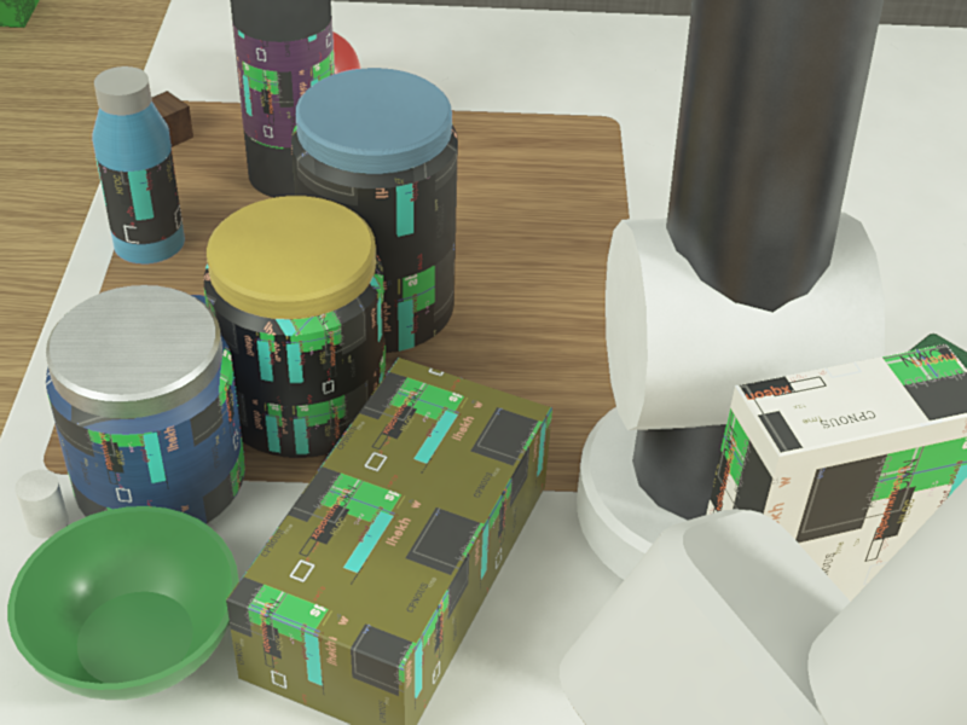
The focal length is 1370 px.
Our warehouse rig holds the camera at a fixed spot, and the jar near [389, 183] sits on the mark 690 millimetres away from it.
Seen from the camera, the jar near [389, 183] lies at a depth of 690 millimetres.
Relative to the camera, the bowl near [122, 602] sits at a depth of 640 millimetres.
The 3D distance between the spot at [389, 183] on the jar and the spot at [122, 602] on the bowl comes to 242 millimetres.
